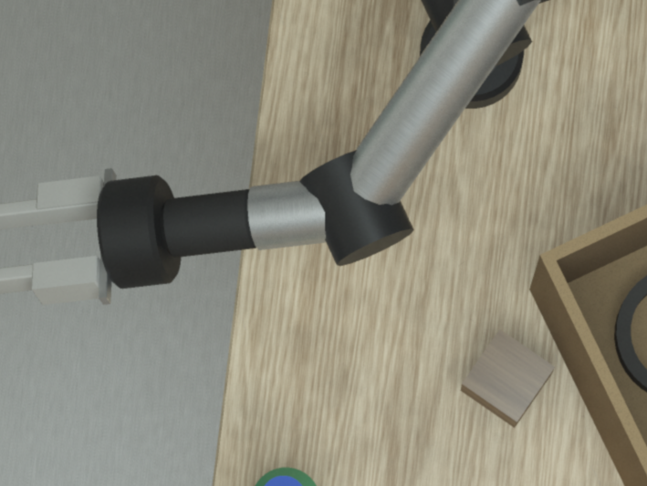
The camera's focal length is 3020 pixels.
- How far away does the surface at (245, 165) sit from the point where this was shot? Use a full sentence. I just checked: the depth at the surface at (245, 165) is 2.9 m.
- Seen from the camera, the surface at (245, 165) lies at a depth of 2.9 m.
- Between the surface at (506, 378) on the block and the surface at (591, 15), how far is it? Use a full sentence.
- In the real scene, the surface at (506, 378) on the block and the surface at (591, 15) are separated by 0.28 m, point to point.
